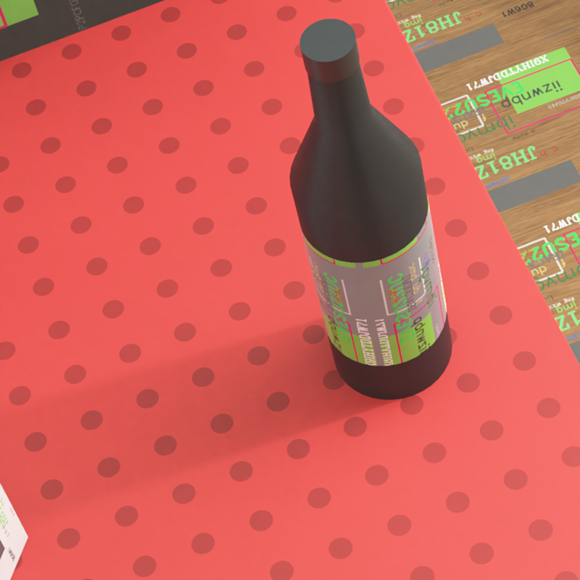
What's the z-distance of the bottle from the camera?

1.27 meters

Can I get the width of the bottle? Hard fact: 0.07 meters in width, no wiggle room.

0.07 meters

